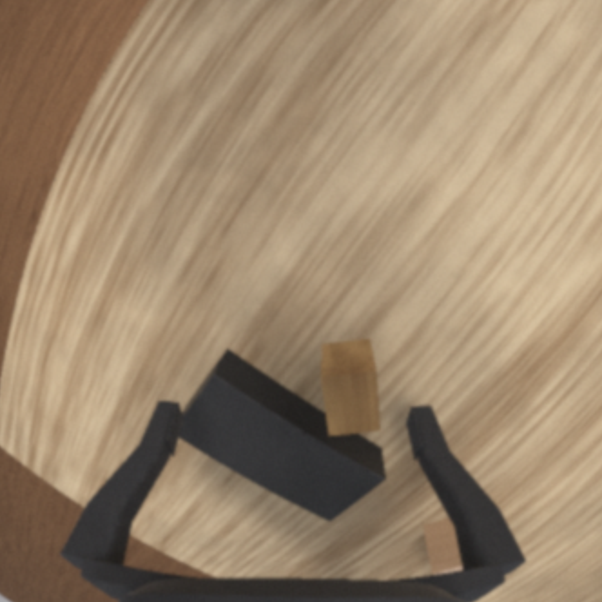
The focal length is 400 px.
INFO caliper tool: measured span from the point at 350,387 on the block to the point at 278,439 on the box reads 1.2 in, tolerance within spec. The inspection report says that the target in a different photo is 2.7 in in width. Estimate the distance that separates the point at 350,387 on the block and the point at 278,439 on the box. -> The distance from the point at 350,387 on the block to the point at 278,439 on the box is 1.2 in.
